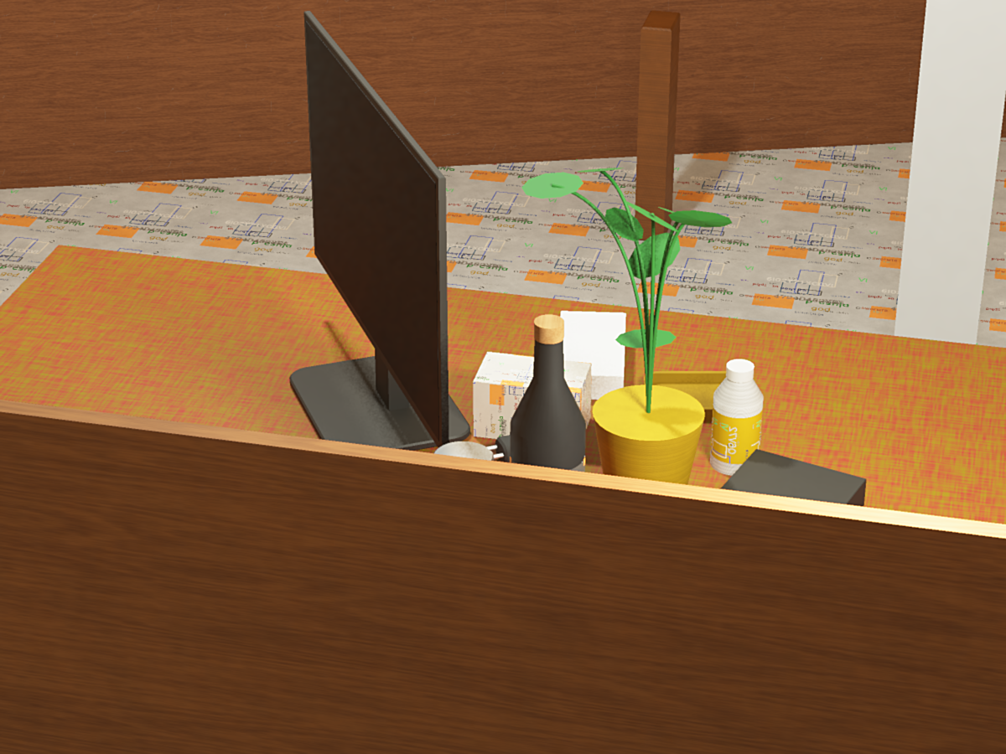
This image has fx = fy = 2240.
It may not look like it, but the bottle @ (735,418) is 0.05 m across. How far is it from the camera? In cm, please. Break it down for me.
Actual size ≈ 5.0 cm (from the question)
Edges: (713, 415), (761, 418)
Size in the image = √((761 − 713)² + (418 − 415)²) = 48 px
Distance = focal length × actual size / size in the image = 2240 × 5.0 / 48 = 233.3 cm
